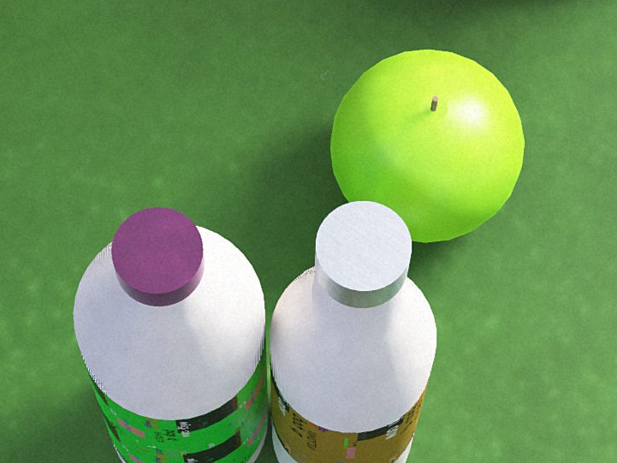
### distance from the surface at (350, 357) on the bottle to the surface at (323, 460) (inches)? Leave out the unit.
4.1

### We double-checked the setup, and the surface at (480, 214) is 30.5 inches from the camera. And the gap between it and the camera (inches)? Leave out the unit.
30.5

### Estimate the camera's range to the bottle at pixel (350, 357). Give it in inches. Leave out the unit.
24.5

